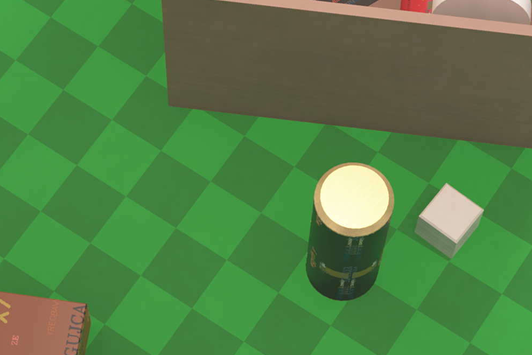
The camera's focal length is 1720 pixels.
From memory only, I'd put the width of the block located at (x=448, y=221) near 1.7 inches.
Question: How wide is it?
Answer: ~1.5 inches

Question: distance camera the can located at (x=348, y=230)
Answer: ~44.2 inches

